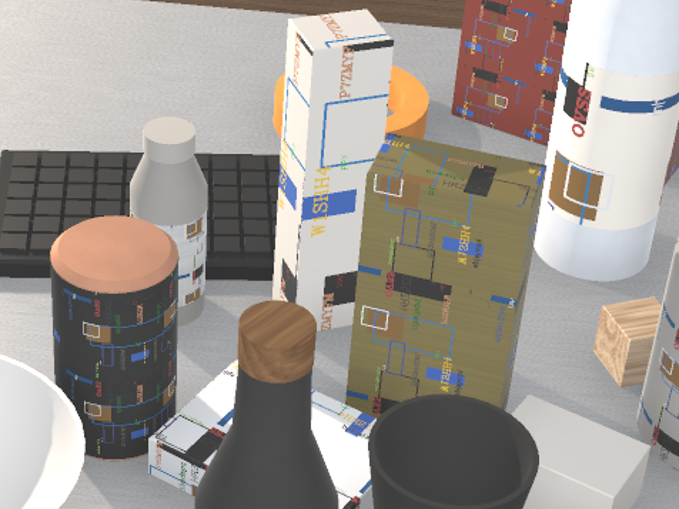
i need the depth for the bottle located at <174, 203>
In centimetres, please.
It's 96.2 cm away.
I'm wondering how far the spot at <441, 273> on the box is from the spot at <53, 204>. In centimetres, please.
Close to 31 cm.
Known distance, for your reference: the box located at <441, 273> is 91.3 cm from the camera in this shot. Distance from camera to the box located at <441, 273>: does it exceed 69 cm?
yes
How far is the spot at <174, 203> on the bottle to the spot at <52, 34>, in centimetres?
It comes to 39.8 cm.
